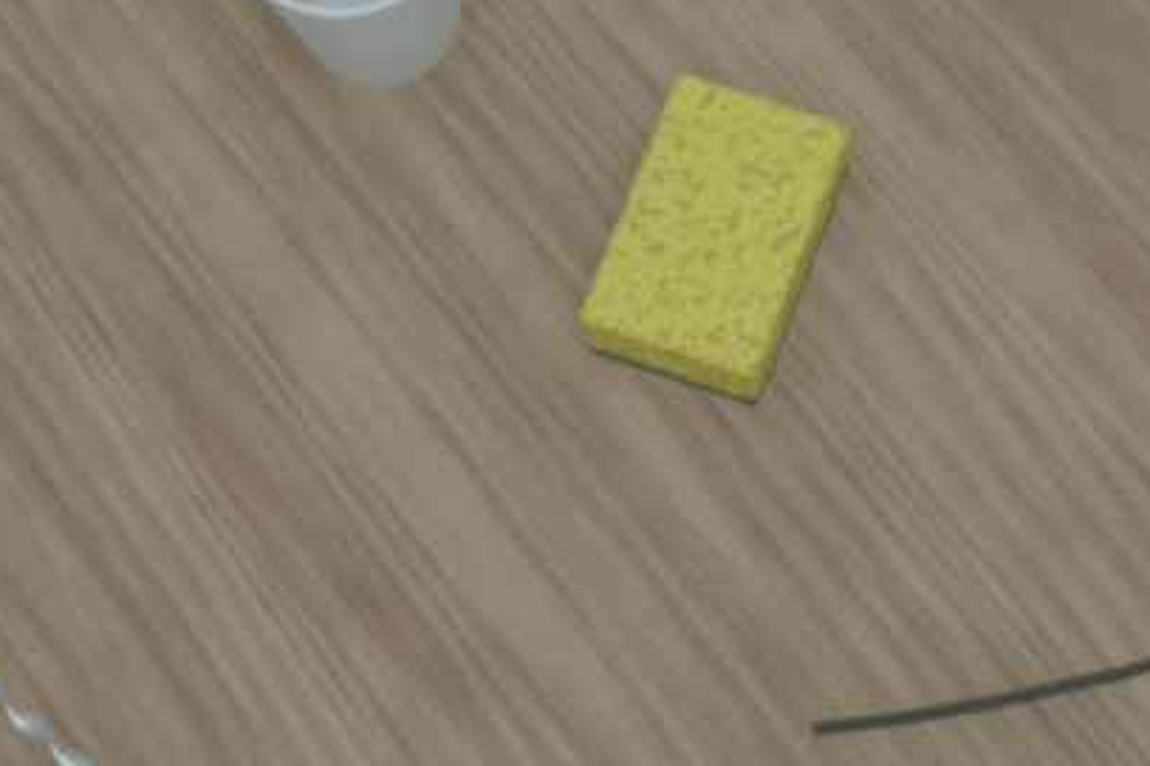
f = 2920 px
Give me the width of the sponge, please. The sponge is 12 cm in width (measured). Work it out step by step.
Actual size: about 12.0 cm (given)
No estimate is needed, so the answer is 12.0 cm.
